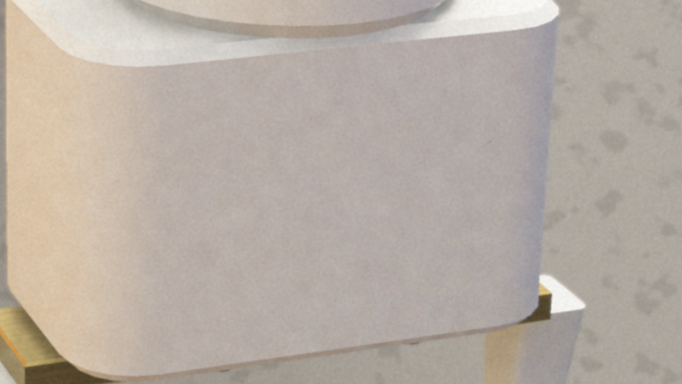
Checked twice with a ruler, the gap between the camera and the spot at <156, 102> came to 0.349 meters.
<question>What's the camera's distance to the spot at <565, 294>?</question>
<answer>It's 0.406 meters away.</answer>
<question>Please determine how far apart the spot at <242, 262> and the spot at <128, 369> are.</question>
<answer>It comes to 0.019 meters.</answer>
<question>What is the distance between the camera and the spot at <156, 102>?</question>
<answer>0.349 meters.</answer>
